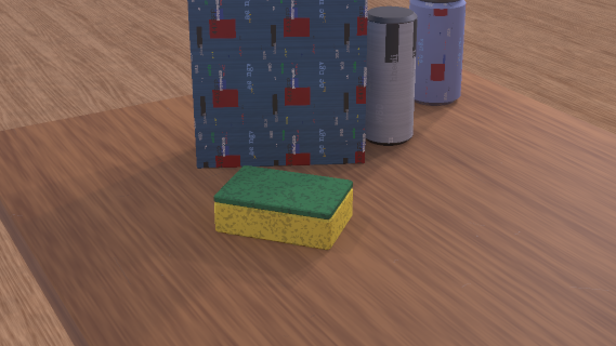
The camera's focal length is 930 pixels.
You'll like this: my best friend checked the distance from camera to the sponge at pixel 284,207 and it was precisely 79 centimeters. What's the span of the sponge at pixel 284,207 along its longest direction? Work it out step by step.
Distance from the camera ≈ 79.0 cm (as stated)
Opposite edges: (214, 197), (350, 216)
Size in pixels = √((350 − 214)² + (216 − 197)²) = 137 px
True size = distance from the camera × size in pixels / focal length = 79.0 × 137 / 930 = 11.6 cm
